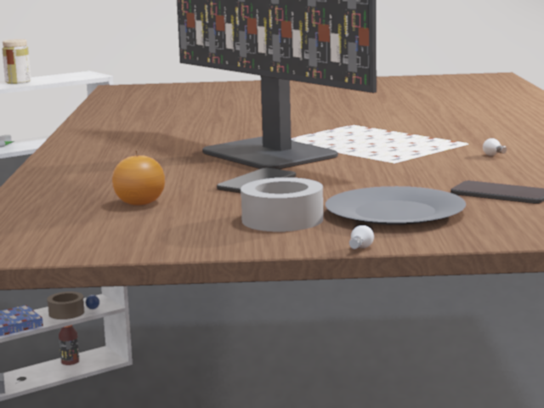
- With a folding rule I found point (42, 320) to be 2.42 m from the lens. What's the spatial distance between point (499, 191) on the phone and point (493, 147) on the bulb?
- about 0.22 m
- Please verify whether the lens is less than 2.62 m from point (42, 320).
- yes
